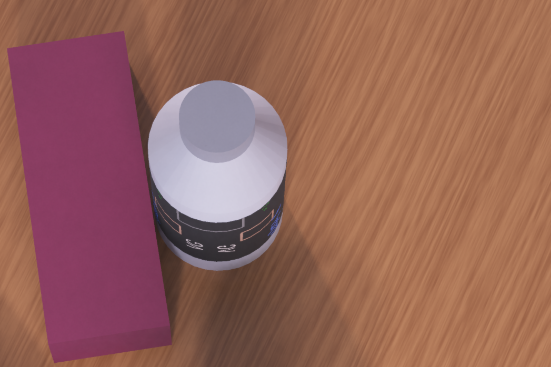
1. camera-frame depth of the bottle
~92 cm
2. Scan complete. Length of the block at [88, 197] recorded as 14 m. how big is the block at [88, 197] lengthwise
I think there's been a mix-up: it looks like 14 cm, not 14 m.
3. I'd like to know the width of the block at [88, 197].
~5 cm
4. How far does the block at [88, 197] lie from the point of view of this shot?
~99 cm
